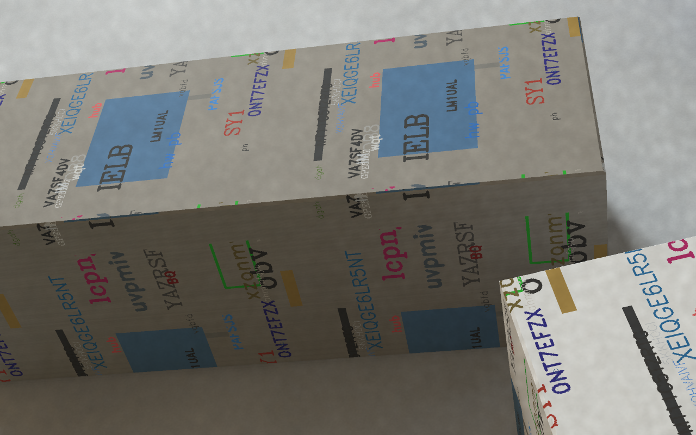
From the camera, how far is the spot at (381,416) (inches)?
14.1
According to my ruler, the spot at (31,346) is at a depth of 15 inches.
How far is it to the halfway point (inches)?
7.5
